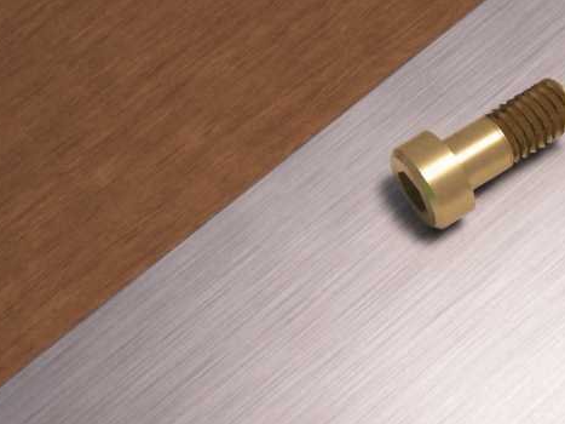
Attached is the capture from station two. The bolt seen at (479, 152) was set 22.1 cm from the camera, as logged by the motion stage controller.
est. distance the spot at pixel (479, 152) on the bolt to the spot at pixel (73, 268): 109.6 cm.
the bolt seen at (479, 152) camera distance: 22.1 cm.
